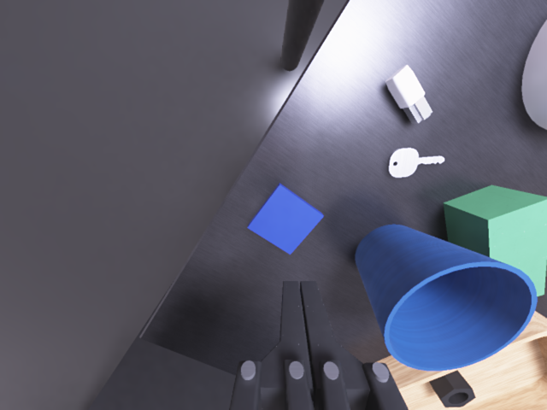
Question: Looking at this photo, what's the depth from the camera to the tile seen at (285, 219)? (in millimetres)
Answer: 168 millimeters

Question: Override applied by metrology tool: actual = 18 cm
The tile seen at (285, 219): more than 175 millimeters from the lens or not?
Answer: Yes

